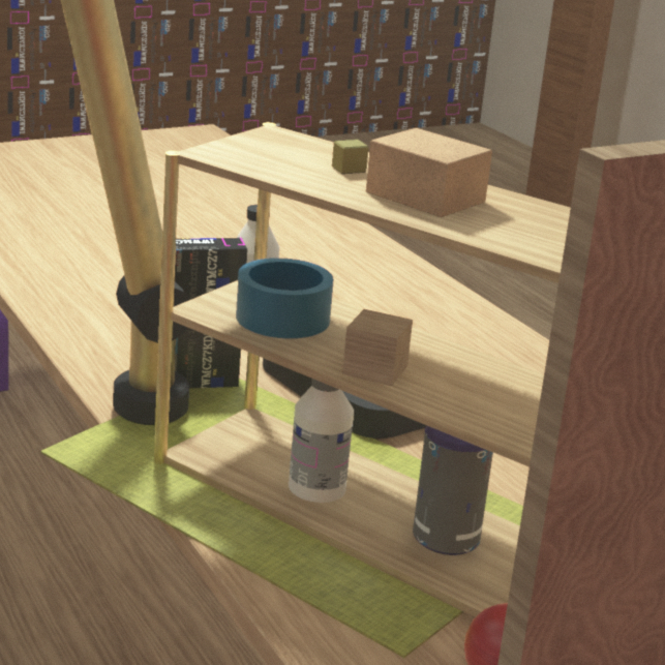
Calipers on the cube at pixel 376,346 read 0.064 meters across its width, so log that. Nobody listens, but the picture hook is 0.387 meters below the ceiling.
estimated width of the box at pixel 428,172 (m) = 0.117
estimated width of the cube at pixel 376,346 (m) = 0.064
